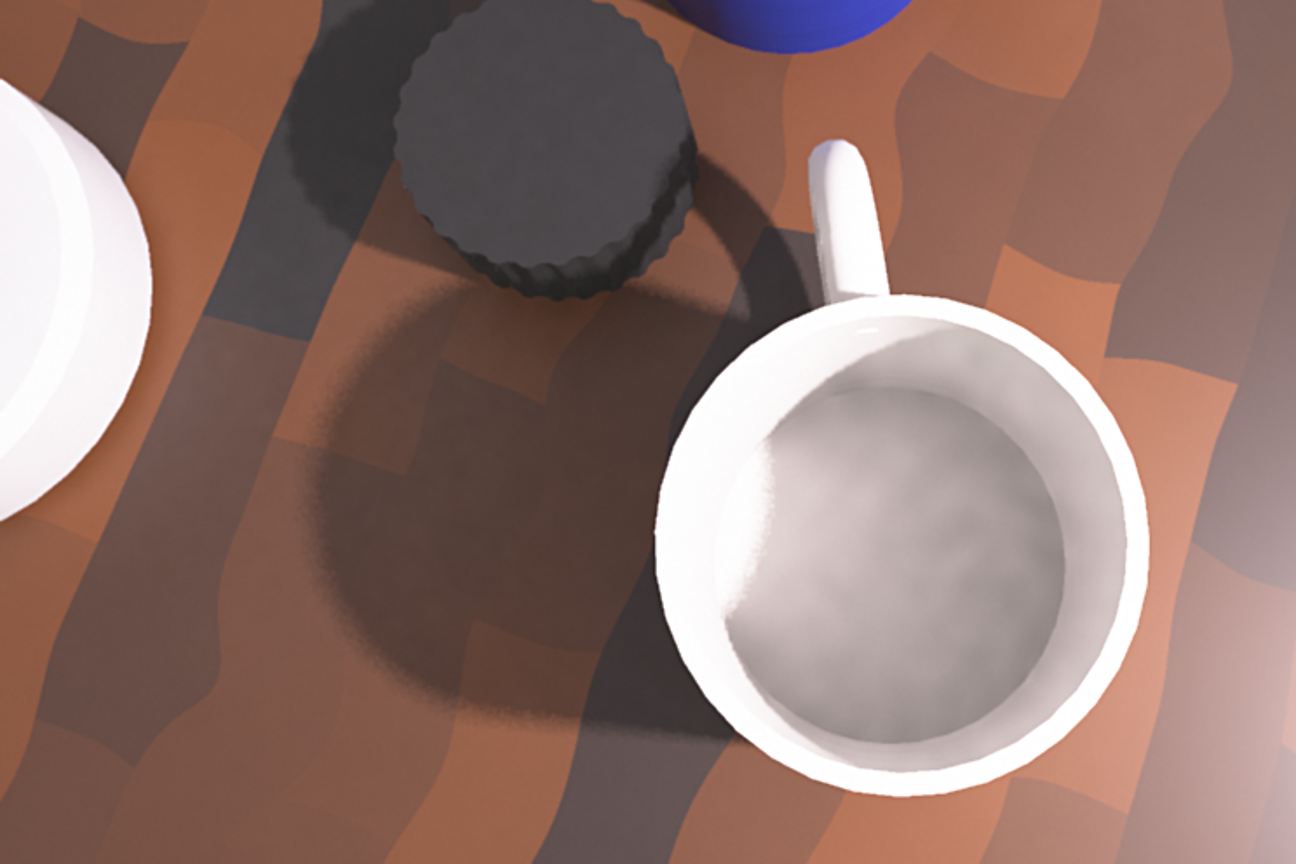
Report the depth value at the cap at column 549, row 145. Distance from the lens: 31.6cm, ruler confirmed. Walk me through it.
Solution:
Depth = 31.6 cm (given)
No estimate is needed, so the answer is 31.6 cm.
